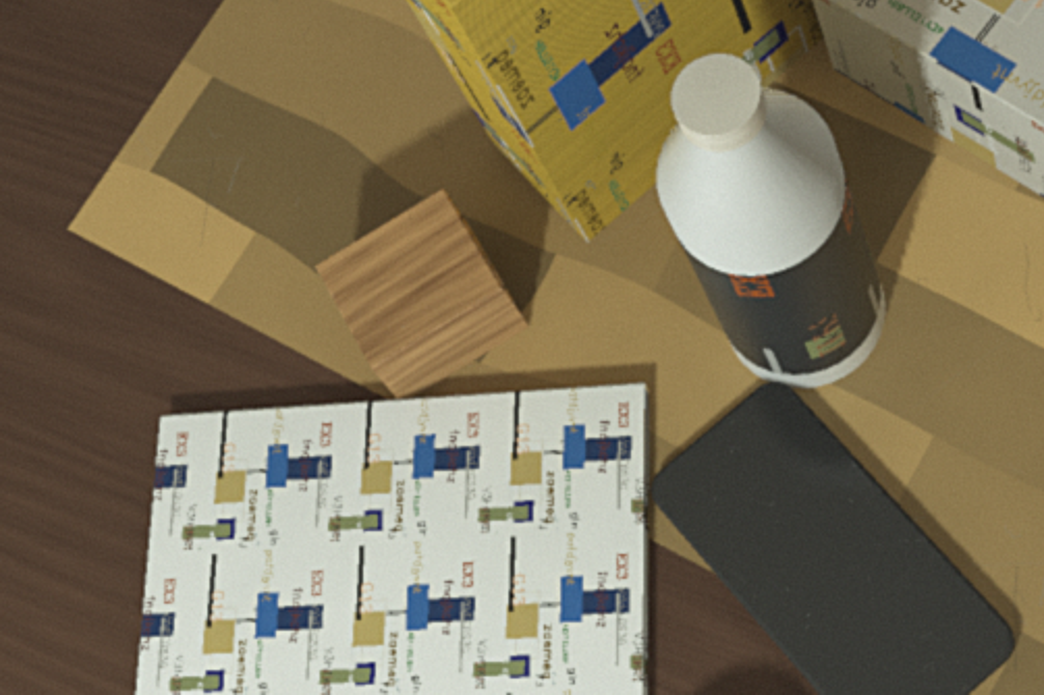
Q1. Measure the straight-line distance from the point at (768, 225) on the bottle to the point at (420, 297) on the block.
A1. 19 centimetres.

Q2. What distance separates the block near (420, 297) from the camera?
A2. 100 centimetres.

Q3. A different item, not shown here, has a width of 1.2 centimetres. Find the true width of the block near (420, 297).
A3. 6 centimetres.

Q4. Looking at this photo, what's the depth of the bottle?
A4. 86.8 centimetres.

